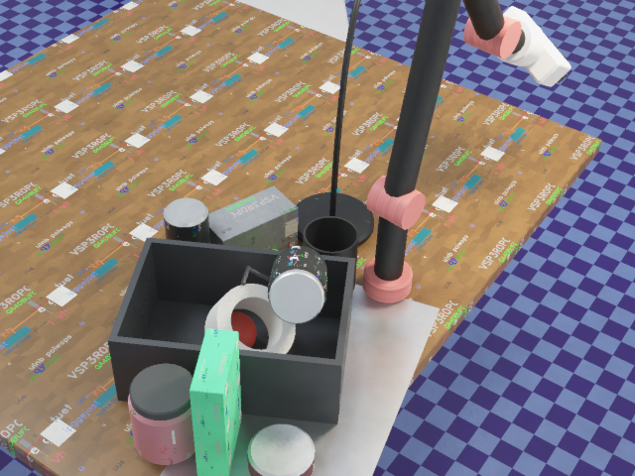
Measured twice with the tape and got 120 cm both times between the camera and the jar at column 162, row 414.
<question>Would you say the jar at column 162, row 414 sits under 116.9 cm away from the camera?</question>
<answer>No</answer>
